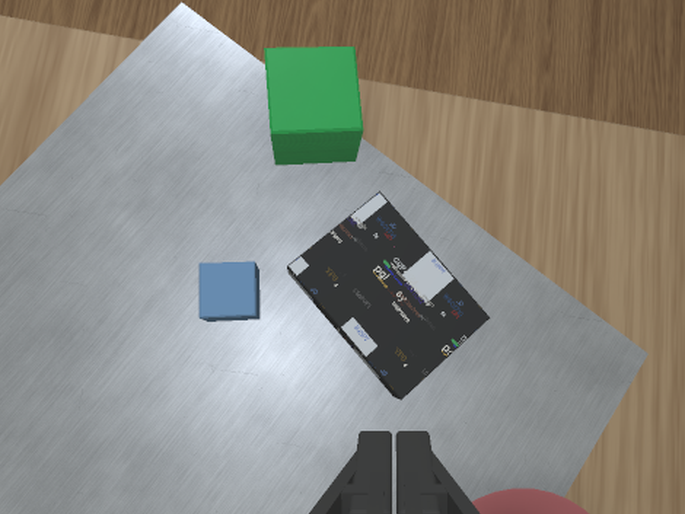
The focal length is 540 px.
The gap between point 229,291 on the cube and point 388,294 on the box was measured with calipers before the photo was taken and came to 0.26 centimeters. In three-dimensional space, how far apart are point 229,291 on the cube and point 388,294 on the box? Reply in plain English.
Roughly 9.5 centimeters. The 0.26 centimeters figure must have the wrong number or unit.

